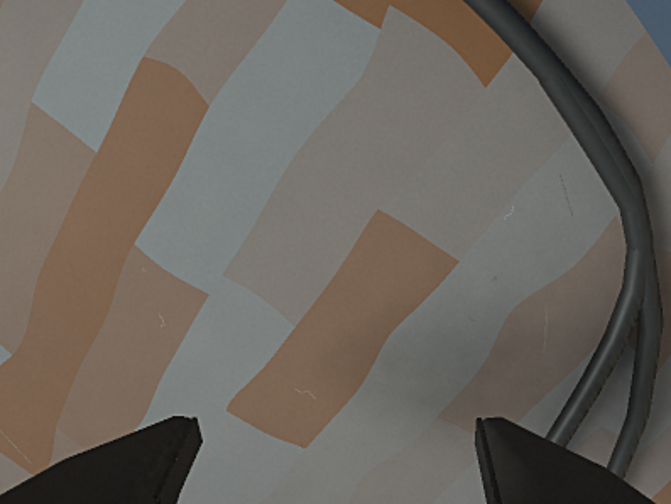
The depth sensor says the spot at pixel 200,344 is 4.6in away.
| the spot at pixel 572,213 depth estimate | 4in |
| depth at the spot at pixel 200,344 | 4.6in |
